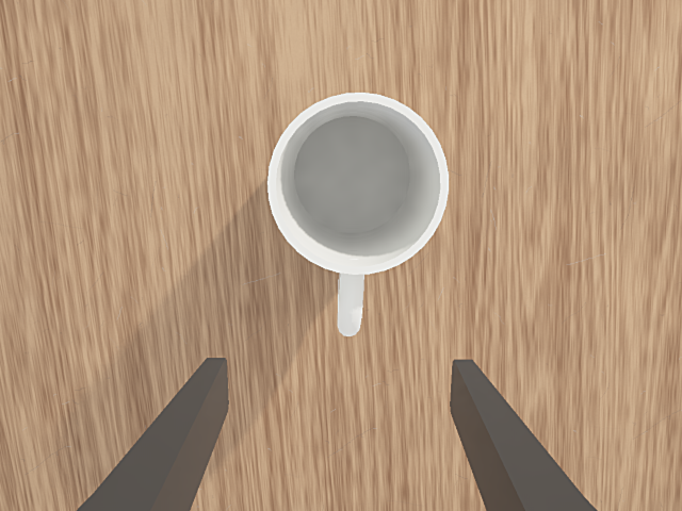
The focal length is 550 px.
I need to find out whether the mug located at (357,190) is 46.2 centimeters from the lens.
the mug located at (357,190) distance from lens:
29.1 centimeters
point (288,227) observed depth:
20.8 centimeters
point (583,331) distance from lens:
31 centimeters
